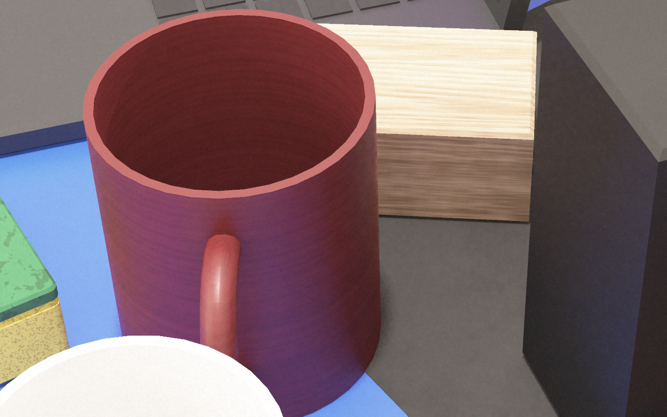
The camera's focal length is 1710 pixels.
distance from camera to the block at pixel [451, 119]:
56.8 cm
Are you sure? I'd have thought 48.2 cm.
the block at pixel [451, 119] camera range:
56.8 cm
